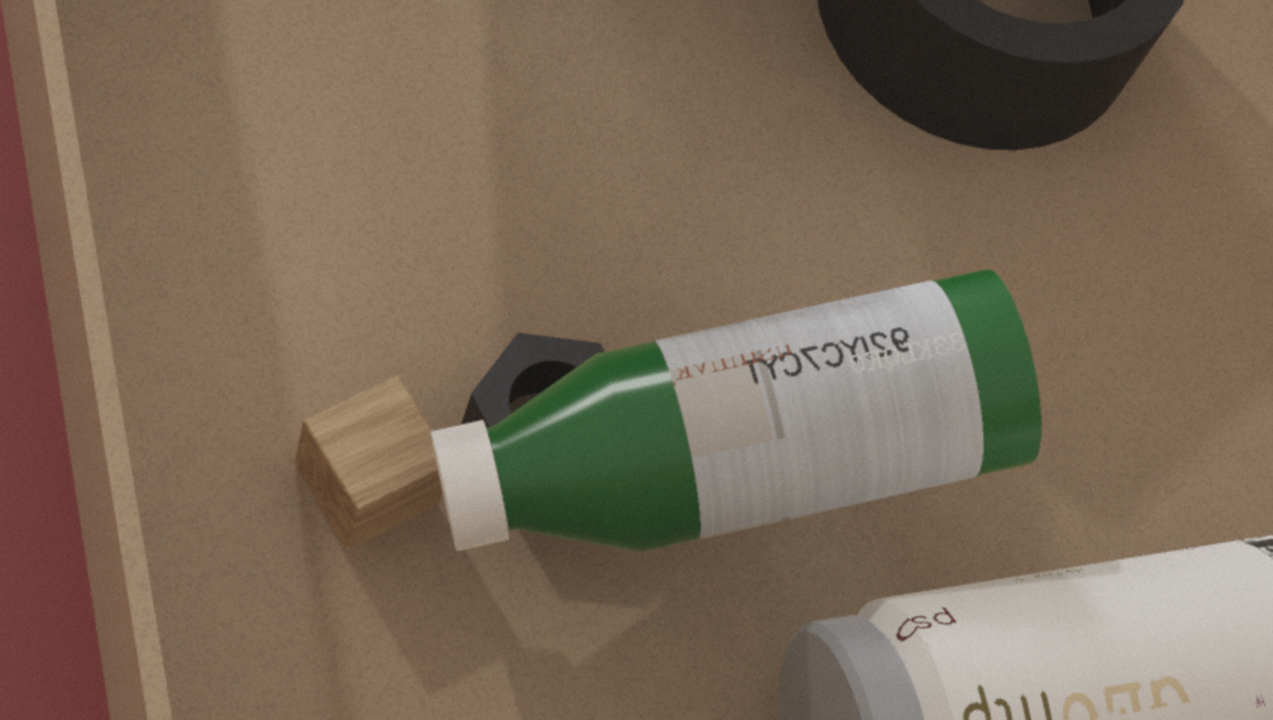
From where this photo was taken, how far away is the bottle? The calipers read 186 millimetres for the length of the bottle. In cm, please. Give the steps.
True span ≈ 18.6 cm (your figure)
Opposite edges: (444, 491), (1031, 361)
Apparent span = √((1031 − 444)² + (491 − 361)²) = 601 px
Focal length ≈ 2400 px
Depth = focal length × true span ÷ apparent span = 2400 × 18.6 ÷ 601 = 74.3 cm
